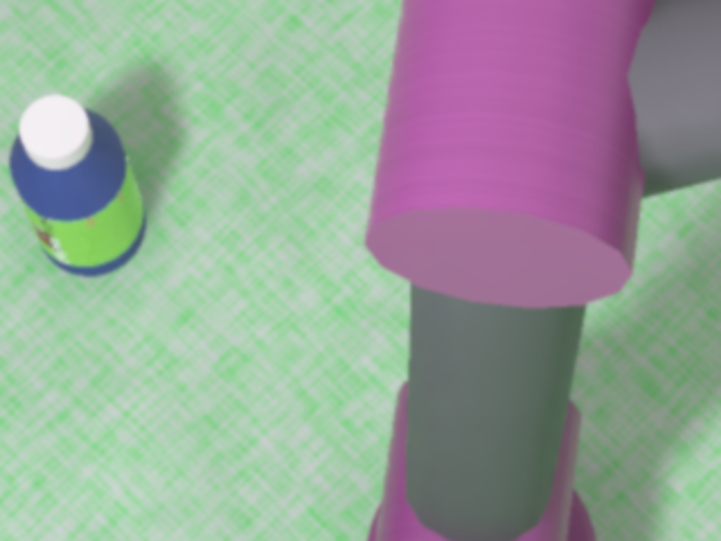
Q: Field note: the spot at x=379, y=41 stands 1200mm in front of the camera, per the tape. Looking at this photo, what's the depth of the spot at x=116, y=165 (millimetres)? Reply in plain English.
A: Depth: 1112mm.
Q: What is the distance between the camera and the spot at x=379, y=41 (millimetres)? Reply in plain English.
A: According to the information above, 1200mm.
